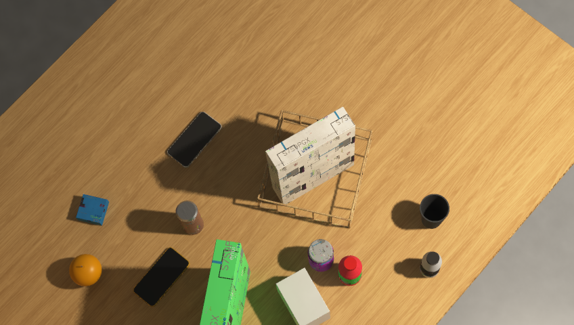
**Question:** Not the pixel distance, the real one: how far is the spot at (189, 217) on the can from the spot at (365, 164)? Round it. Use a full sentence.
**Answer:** The direct distance between the spot at (189, 217) on the can and the spot at (365, 164) works out to 47 cm.

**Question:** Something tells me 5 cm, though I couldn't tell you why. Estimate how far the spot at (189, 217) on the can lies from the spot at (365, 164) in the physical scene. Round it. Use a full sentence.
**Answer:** Measured in 3D, the distance from the spot at (189, 217) on the can to the spot at (365, 164) is 47 cm.

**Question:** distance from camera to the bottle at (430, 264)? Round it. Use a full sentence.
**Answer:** The distance between the lens and the bottle at (430, 264) is 269 cm.

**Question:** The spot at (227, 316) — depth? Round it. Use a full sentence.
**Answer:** The camera sees the spot at (227, 316) at a depth of 249 cm.

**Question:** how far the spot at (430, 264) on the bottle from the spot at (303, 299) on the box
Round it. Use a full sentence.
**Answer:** The 3D distance between the spot at (430, 264) on the bottle and the spot at (303, 299) on the box comes to 31 cm.

